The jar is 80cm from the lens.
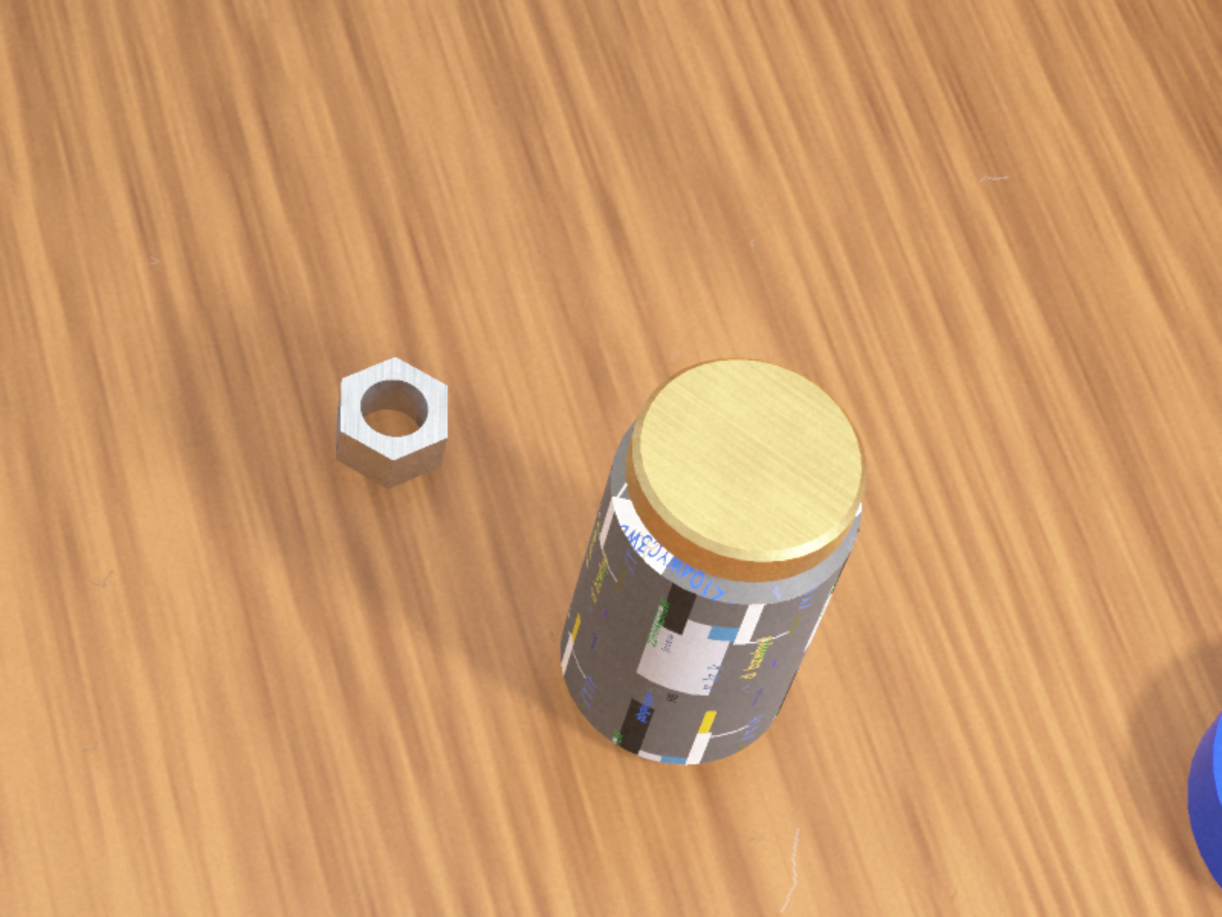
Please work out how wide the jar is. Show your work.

Distance from the camera ≈ 80.0 cm (given)
Opposite edges: (598, 512), (824, 609)
Span in pixels = √((824 − 598)² + (609 − 512)²) = 246 px
Focal length ≈ 2980 px
Physical span = distance from the camera × span in pixels ÷ focal length = 80.0 × 246 ÷ 2980 = 6.6 cm
